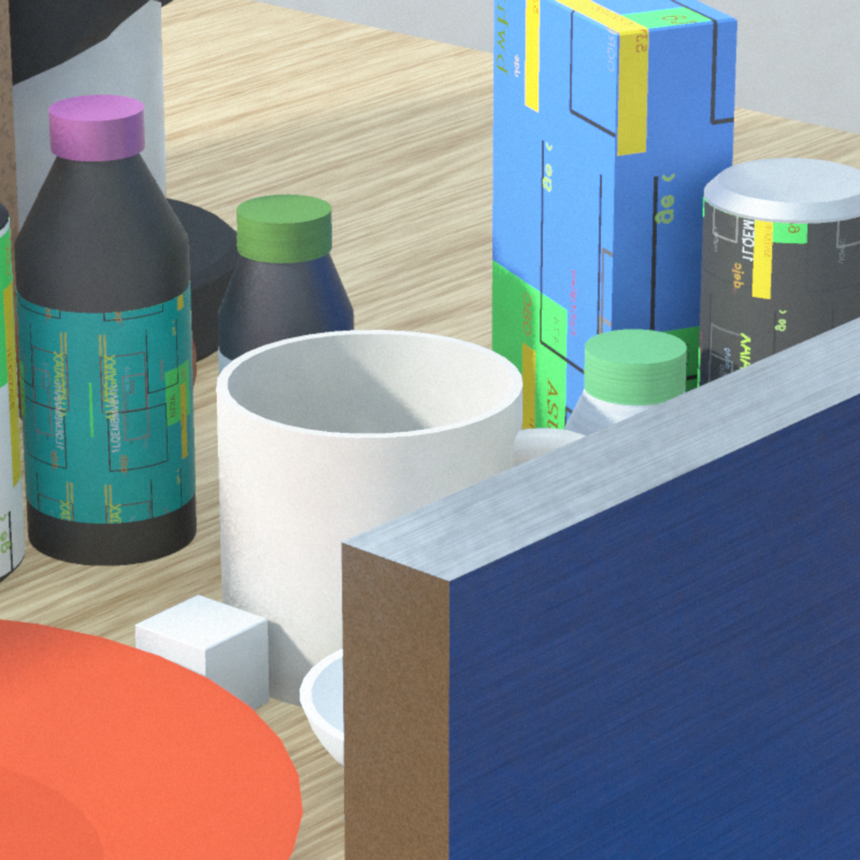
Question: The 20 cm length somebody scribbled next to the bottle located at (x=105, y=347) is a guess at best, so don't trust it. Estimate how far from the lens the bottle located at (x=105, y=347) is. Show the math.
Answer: Real size ≈ 15.1 cm
Endpoints: (96, 94), (112, 565)
Apparent size = √((112 − 96)² + (565 − 94)²) = 471 px
Focal length ≈ 3380 px
Depth = focal length × real size ÷ apparent size = 3380 × 15.1 ÷ 471 = 108.4 cm
